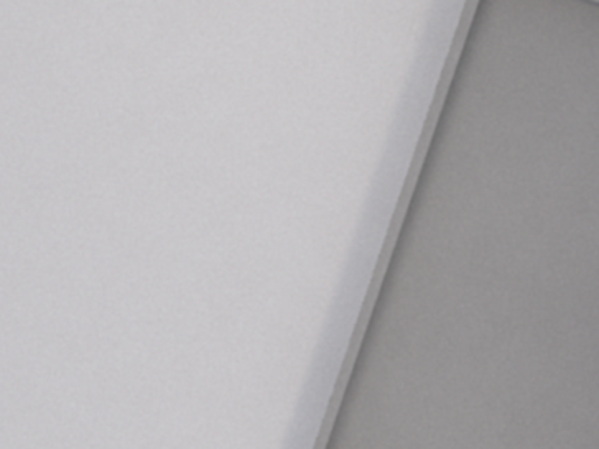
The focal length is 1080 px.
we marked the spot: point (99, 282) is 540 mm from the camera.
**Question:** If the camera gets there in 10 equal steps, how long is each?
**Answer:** 54 mm

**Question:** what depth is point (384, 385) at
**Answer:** roughly 526 mm

